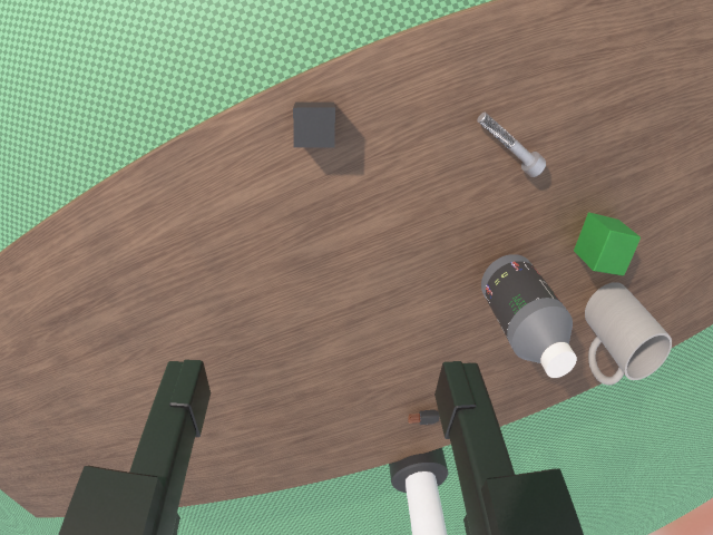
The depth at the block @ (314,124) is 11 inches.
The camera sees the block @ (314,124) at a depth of 11 inches.
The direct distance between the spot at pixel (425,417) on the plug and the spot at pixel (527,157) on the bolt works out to 11.4 inches.
